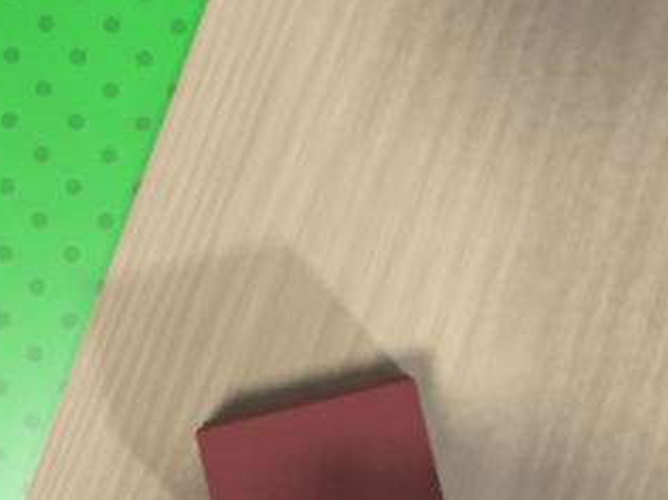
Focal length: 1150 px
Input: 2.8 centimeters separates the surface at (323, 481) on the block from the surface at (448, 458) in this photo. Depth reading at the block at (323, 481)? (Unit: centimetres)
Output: Around 17.1 centimeters
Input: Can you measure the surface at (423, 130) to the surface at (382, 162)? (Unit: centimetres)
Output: Around 0.9 centimeters
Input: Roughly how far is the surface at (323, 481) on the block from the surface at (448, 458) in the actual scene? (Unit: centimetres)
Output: 2.8 centimeters
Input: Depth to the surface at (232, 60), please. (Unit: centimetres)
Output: Around 19.3 centimeters
